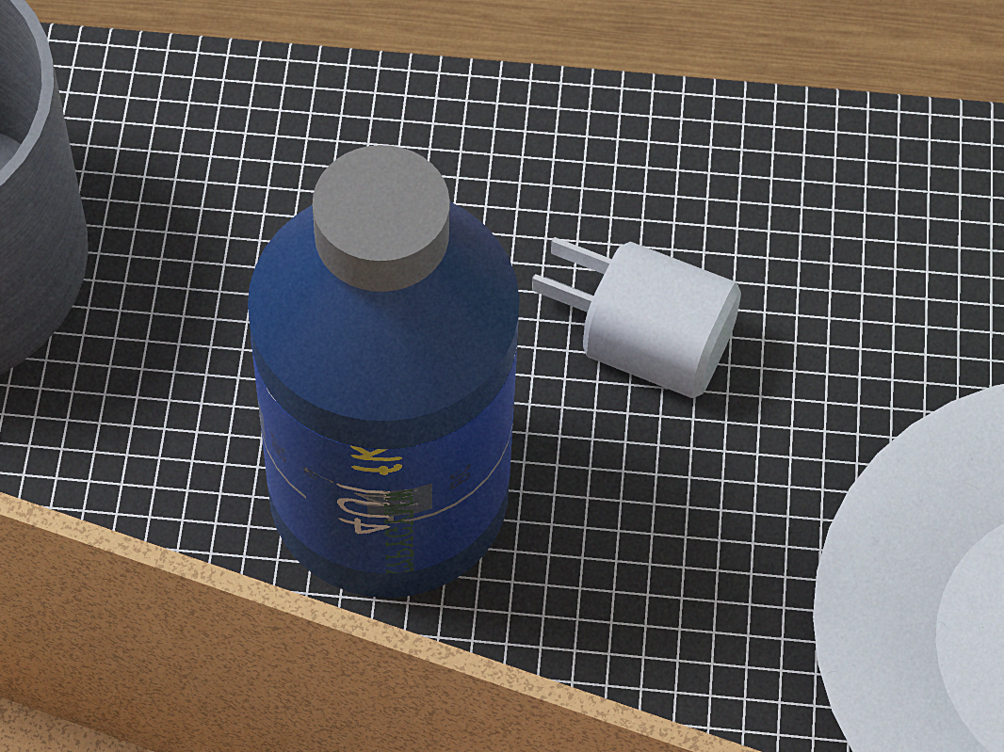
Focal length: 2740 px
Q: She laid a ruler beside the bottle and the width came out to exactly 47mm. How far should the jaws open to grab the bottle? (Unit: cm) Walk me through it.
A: Physical size ≈ 4.7 cm (from the question)
There's nothing to calculate: the width is 4.7 cm.
